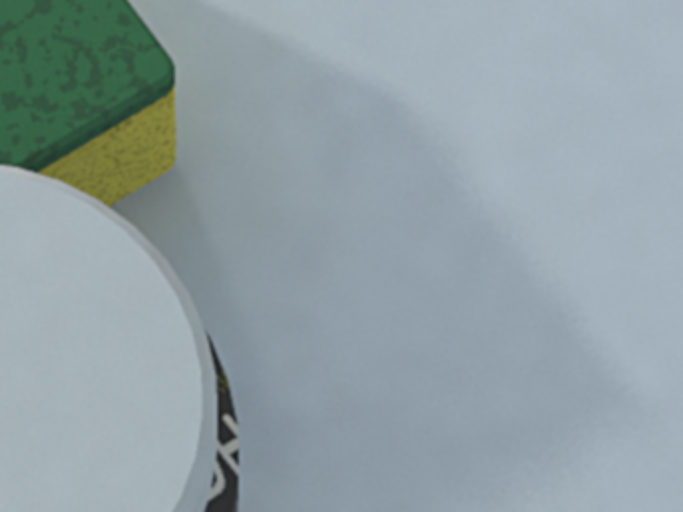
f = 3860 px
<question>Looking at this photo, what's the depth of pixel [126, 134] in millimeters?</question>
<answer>Maybe 620 mm.</answer>
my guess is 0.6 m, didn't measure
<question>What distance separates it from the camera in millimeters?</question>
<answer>620 mm or so.</answer>
